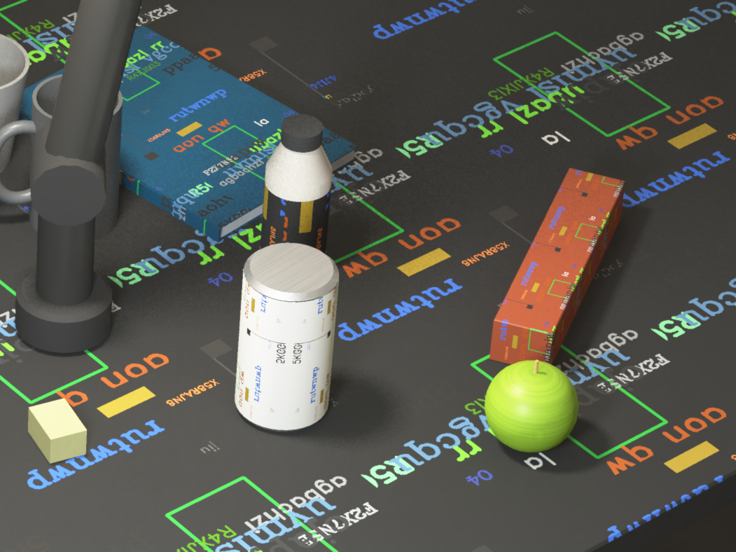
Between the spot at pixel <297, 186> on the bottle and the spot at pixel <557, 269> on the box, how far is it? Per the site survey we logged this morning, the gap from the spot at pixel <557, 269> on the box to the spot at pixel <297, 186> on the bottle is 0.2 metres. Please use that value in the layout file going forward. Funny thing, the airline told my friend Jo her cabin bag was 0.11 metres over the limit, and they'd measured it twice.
0.2 metres
